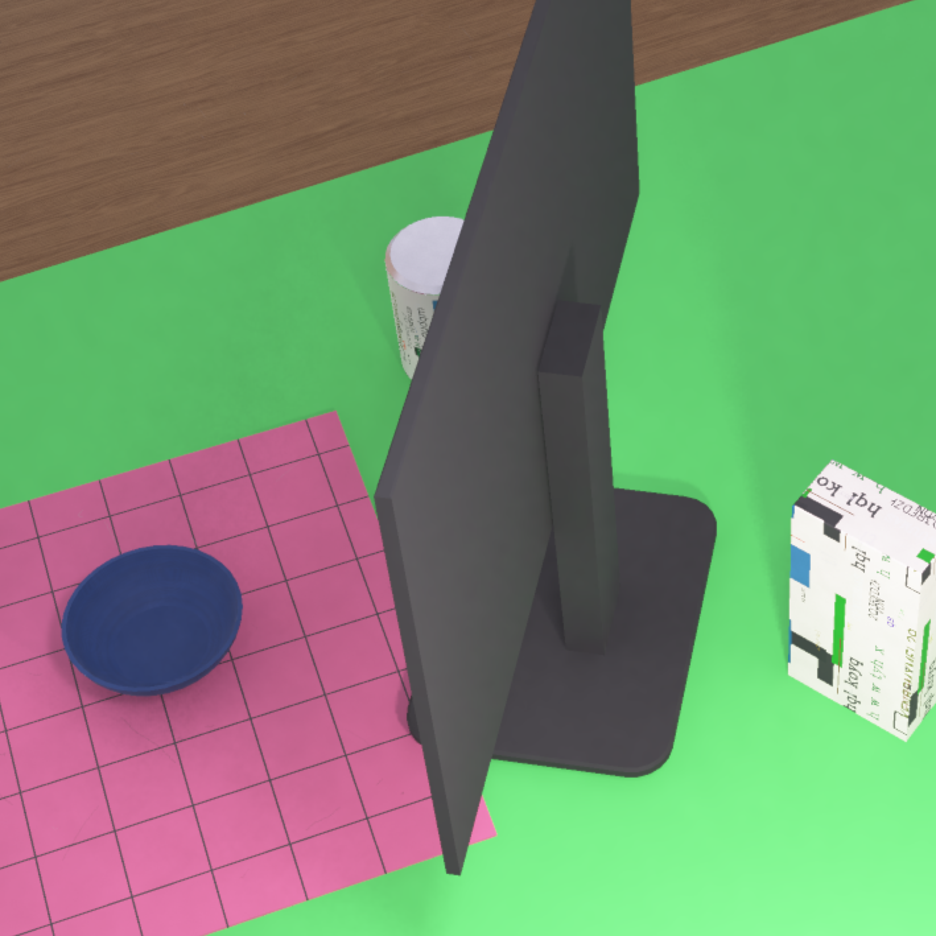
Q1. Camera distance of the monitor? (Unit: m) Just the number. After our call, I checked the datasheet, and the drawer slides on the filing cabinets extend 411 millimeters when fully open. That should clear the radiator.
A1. 1.36

